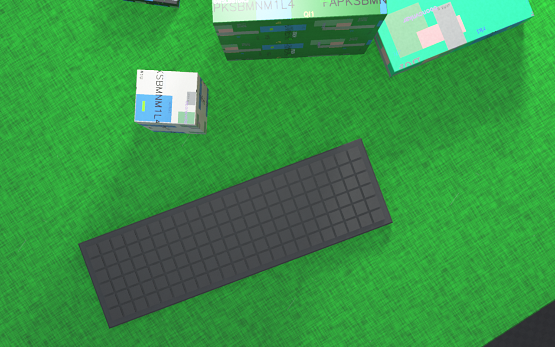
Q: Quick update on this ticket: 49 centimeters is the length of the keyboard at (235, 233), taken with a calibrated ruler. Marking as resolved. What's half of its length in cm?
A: 24.5 centimeters
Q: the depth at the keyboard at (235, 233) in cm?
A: 158.3 centimeters
